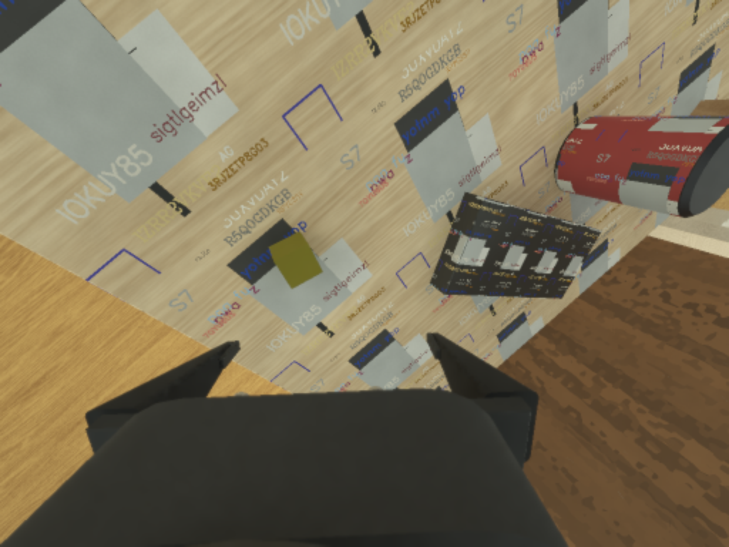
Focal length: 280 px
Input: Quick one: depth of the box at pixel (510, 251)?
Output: 29 cm
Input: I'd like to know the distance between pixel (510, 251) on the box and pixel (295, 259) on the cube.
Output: 21.8 cm
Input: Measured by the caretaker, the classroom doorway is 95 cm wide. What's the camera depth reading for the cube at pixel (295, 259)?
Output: 19.8 cm
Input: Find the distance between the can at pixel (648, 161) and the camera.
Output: 22.6 cm
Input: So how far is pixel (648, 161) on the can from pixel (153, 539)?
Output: 34 cm
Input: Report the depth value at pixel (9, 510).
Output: 110.3 cm
